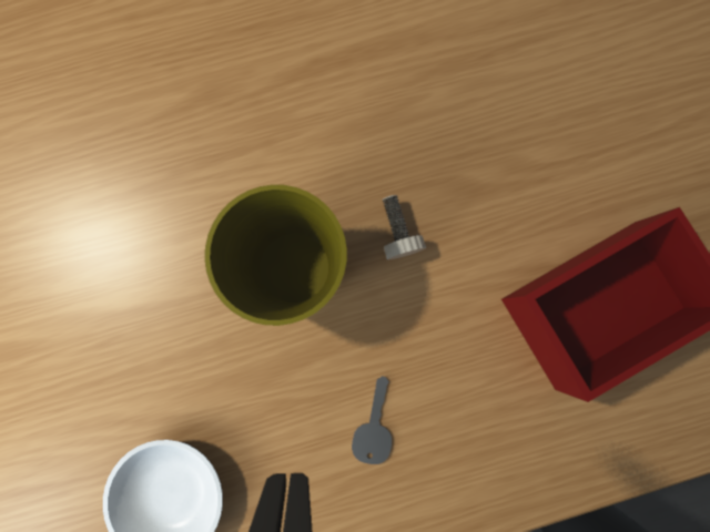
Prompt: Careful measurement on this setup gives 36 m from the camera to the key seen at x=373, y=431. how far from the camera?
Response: That 36 m doesn't fit this picture. I'd estimate 36.4cm.

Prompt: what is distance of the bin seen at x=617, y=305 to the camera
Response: 37.2cm

